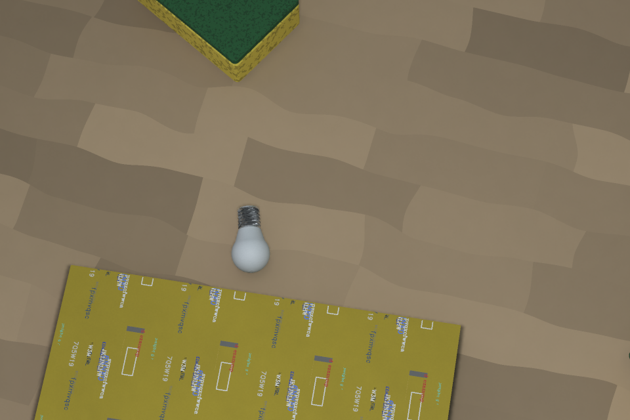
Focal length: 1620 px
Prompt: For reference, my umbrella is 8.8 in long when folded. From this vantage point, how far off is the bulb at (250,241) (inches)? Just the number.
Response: 38.3

